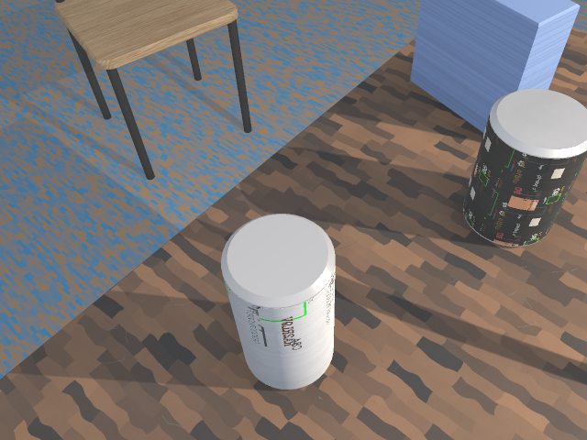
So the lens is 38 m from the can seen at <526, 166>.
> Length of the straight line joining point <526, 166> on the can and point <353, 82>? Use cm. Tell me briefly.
About 176.9 cm apart.
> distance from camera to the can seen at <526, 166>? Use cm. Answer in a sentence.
I think there's been a mix-up: it looks like 38.2 cm, not 38 m.
